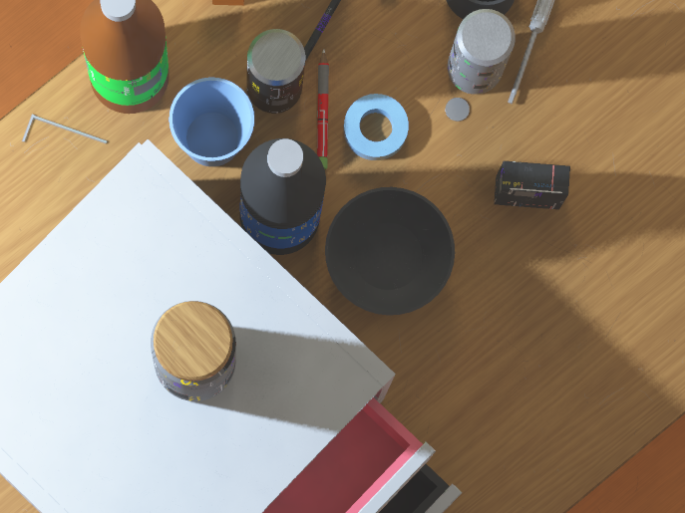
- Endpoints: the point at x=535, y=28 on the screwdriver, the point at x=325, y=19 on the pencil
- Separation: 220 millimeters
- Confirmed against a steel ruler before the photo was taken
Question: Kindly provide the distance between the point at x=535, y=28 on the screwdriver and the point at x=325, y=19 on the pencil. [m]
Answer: 0.22 metres, going by the figure you gave.

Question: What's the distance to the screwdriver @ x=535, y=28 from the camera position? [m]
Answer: 3.18 metres.

